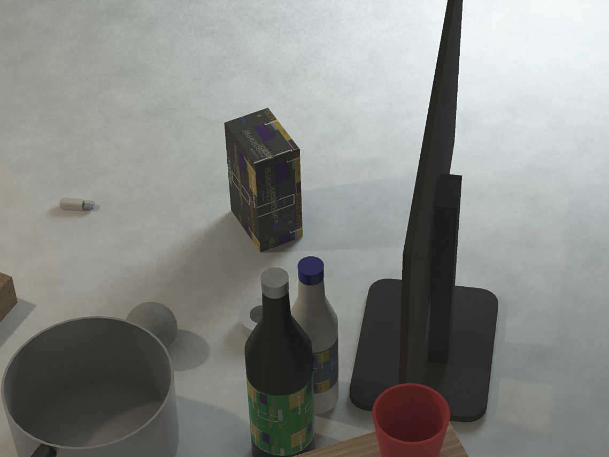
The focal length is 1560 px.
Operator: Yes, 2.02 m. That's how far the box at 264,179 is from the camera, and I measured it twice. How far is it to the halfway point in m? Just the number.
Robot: 1.01
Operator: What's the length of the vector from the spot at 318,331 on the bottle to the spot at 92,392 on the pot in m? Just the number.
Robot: 0.32
